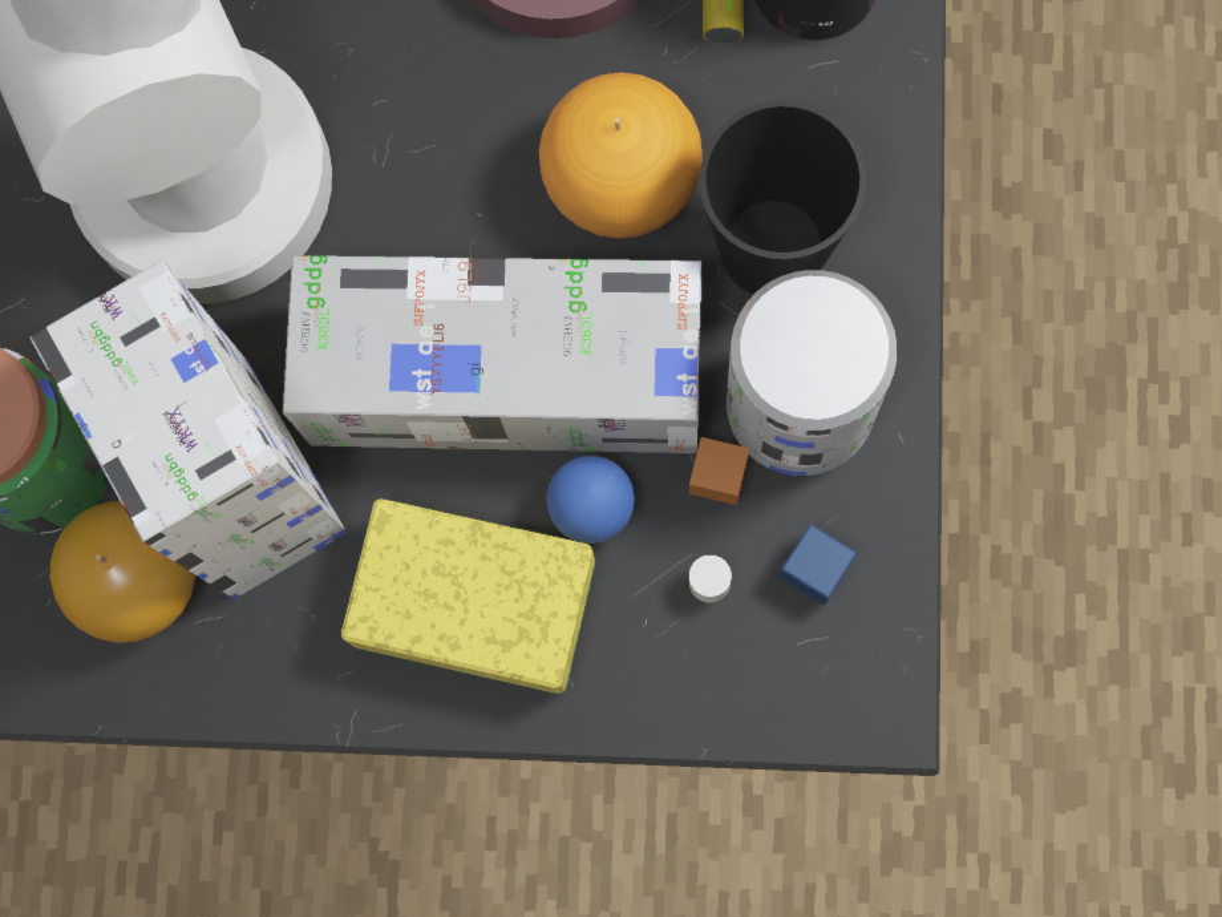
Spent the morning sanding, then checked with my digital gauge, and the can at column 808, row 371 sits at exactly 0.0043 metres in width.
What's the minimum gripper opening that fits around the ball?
approx. 0.042 metres
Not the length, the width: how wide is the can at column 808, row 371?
I think there's been a mix-up: it looks like 0.072 metres, not 0.0043 metres.
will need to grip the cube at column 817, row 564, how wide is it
approx. 0.026 metres
